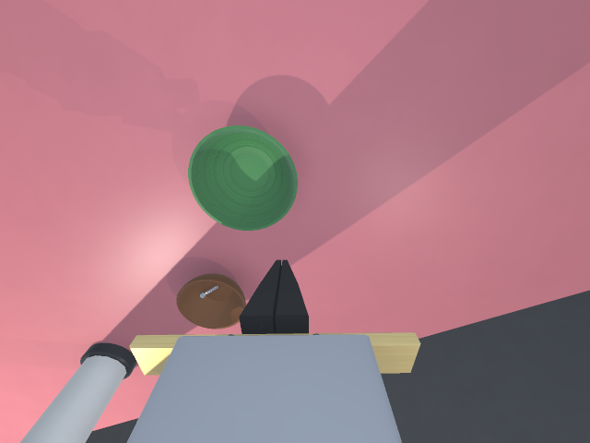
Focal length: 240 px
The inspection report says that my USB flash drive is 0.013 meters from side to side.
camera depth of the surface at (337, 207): 0.314 meters
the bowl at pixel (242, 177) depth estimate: 0.29 meters
